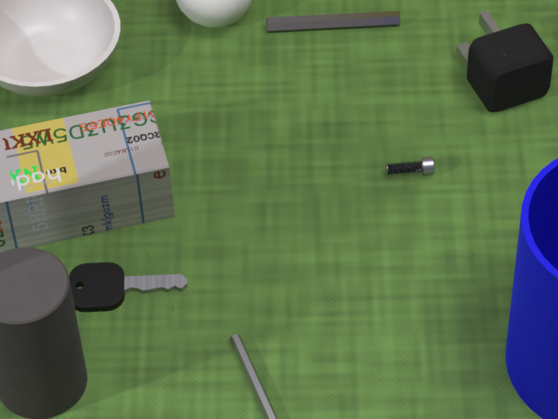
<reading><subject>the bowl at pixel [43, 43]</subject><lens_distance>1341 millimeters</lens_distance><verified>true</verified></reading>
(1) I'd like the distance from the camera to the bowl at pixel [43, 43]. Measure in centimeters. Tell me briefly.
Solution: From what you told me, 134.1 centimeters.
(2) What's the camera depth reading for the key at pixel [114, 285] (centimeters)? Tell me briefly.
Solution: 119.8 centimeters from the camera.
